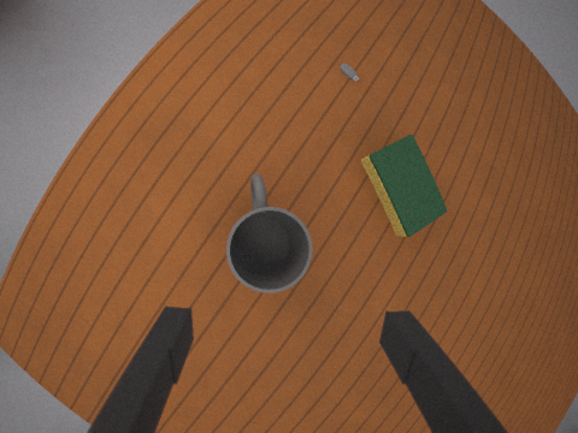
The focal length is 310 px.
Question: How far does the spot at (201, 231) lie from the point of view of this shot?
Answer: That's 344 mm.

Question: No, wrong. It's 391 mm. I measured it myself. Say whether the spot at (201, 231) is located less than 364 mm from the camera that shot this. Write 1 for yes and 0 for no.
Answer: 0

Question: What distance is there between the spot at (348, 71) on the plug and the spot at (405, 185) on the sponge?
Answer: Straight line: 191 mm.

